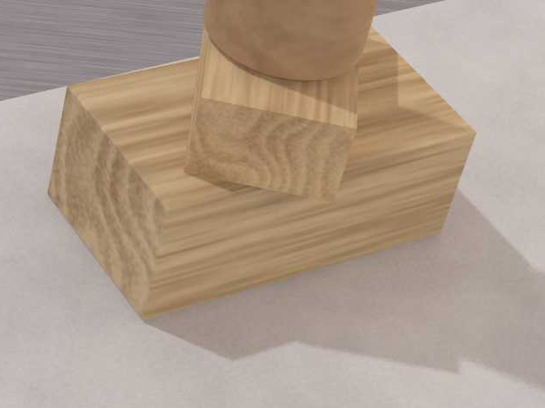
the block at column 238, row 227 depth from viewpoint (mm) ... 416
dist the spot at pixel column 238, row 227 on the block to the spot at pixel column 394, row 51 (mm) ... 71
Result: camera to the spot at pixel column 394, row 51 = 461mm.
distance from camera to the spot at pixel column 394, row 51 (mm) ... 461
